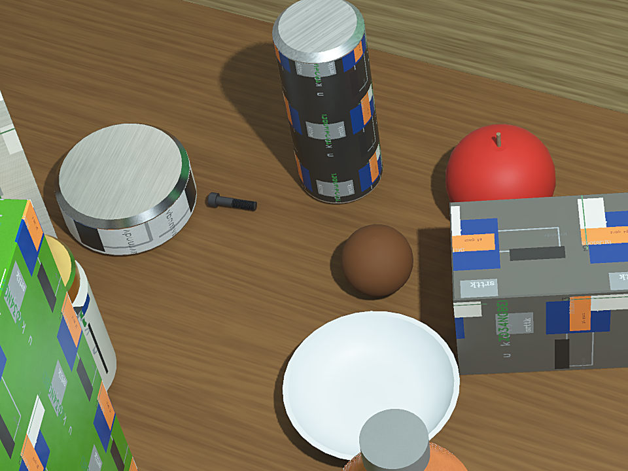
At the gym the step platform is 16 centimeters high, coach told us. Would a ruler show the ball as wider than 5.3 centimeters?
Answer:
Nope.
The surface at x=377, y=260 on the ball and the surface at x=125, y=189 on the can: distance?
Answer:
16.8 centimeters.
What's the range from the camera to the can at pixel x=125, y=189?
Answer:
101.6 centimeters.
